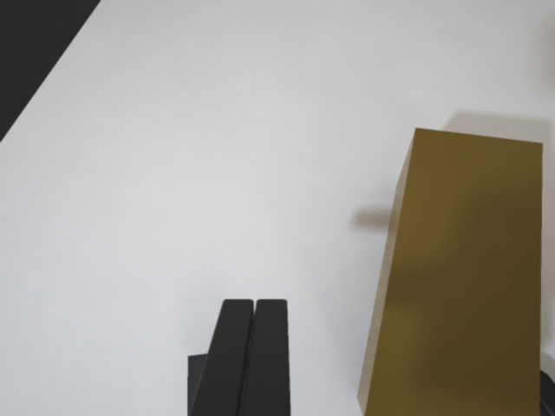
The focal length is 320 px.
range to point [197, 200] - 239 millimeters
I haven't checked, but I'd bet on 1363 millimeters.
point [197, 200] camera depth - 239 millimeters
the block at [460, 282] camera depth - 128 millimeters
